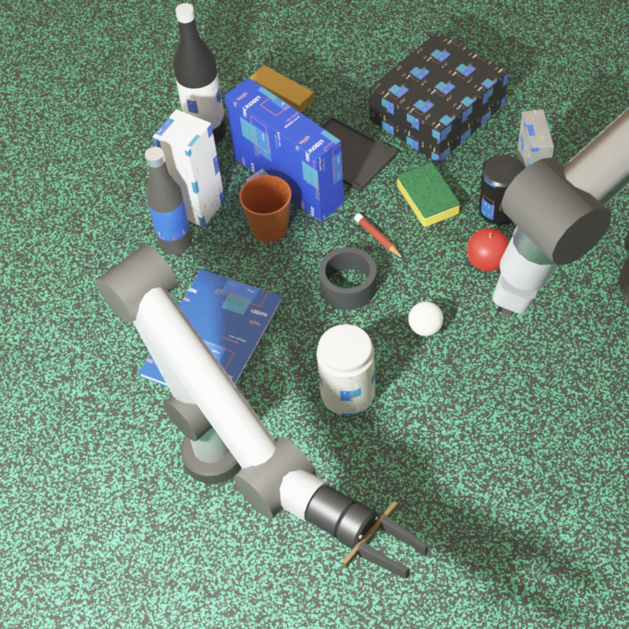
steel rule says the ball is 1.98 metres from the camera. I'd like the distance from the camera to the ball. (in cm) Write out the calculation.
Depth: about 198.0 cm, as given
There's nothing to calculate: the depth is 198.0 cm.
